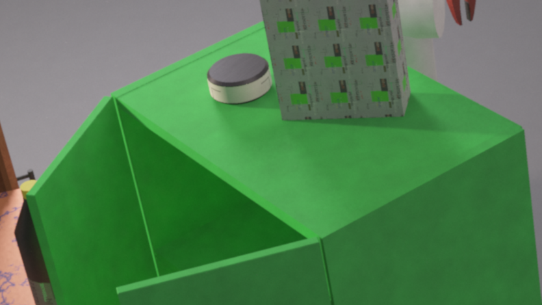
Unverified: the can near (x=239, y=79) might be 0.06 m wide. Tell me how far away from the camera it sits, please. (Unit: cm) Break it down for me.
True size ≈ 8.3 cm
Edges: (209, 85), (269, 72)
Size in pixels = √((269 - 209)² + (85 - 72)²) = 61 px
Focal length ≈ 1790 px
Distance from the camera = focal length × true size / size in pixels = 1790 × 8.3 / 61 = 243.6 cm
